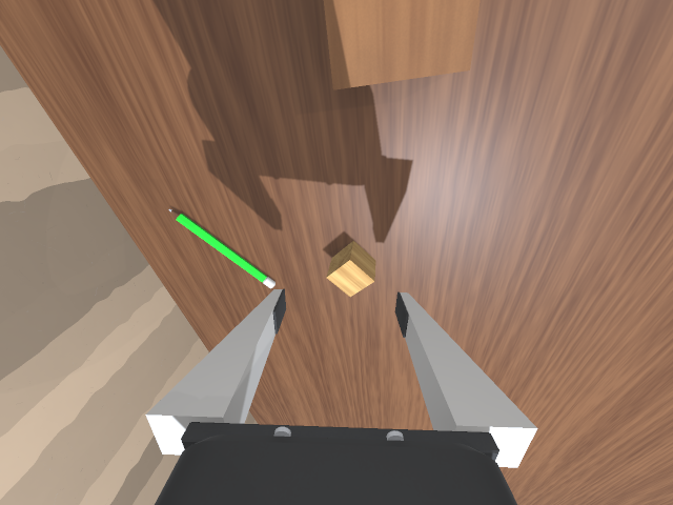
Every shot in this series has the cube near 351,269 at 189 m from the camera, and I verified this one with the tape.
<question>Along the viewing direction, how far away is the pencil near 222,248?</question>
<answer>226 mm</answer>
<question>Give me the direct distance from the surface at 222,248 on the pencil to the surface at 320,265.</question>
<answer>91 mm</answer>
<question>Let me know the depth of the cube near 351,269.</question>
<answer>189 m can't be right. It looks like about 189 mm.</answer>
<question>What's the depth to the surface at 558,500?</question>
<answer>462 mm</answer>
